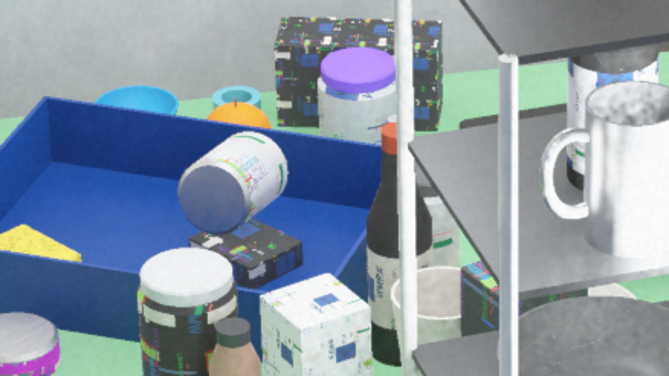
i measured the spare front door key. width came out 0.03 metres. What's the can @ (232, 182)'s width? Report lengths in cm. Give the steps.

Distance ≈ 338.3 cm
Edge pixels: (210, 153), (255, 213)
Size in pixels = sqrt((255 - 210)^2 + (213 - 153)^2) = 75 px
Focal length ≈ 3570 px
Real size = distance * size in pixels / focal length = 338.3 * 75 / 3570 = 7.1 cm
